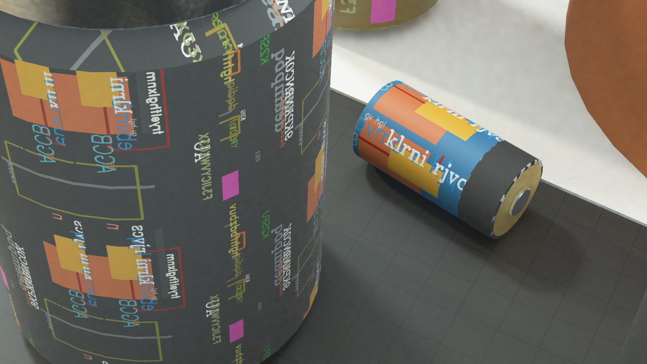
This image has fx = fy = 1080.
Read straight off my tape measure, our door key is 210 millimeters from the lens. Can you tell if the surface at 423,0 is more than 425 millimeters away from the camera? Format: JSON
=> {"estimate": false}
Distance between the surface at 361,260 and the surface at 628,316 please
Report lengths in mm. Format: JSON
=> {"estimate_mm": 74}
